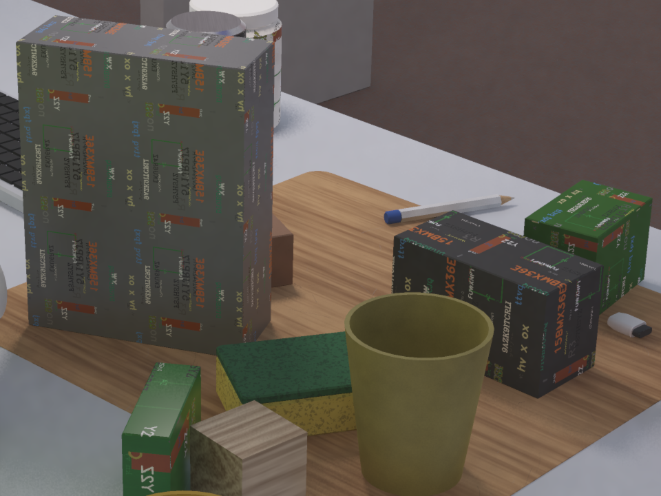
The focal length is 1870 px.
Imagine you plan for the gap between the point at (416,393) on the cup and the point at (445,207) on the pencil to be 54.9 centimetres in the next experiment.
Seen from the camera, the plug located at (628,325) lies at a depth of 130.1 centimetres.
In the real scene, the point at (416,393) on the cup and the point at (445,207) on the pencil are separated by 43.5 centimetres, point to point.
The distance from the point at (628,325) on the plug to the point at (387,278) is 18.7 centimetres.
